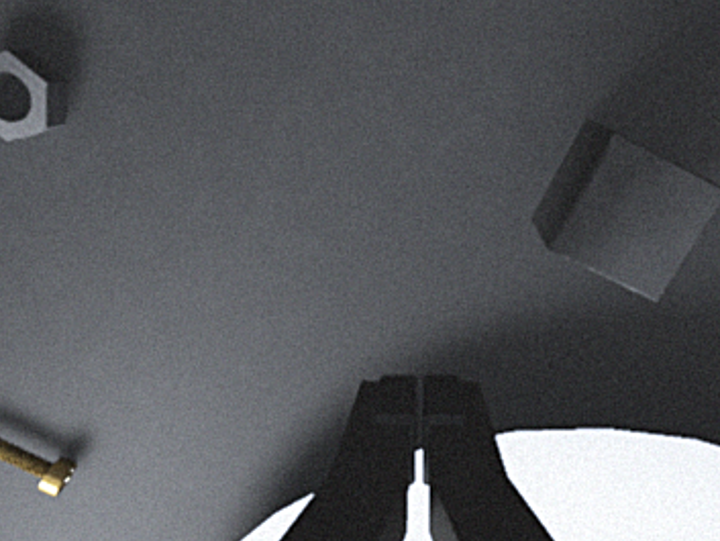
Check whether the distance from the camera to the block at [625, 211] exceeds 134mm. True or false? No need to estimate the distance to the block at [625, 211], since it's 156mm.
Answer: true
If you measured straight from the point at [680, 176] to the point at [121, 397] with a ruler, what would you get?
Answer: approx. 190mm
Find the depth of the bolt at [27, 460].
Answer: approx. 232mm
